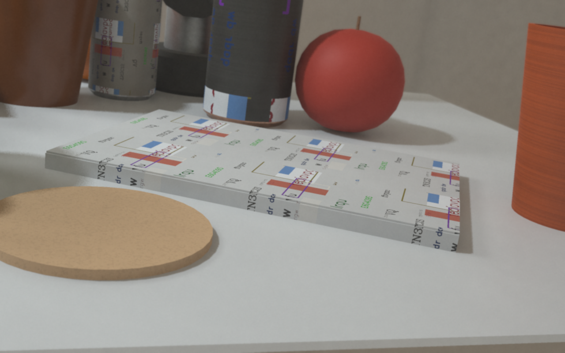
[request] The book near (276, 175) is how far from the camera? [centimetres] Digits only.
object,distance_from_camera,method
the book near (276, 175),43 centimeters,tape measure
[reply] 43
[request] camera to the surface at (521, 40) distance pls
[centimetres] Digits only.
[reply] 456.1
